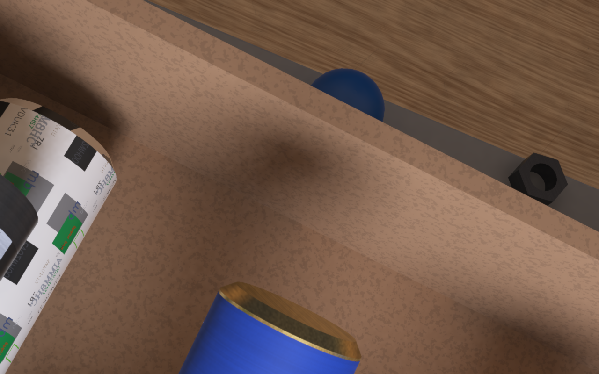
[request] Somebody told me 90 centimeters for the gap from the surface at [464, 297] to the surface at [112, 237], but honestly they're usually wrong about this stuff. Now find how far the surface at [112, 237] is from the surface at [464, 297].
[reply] 18 centimeters
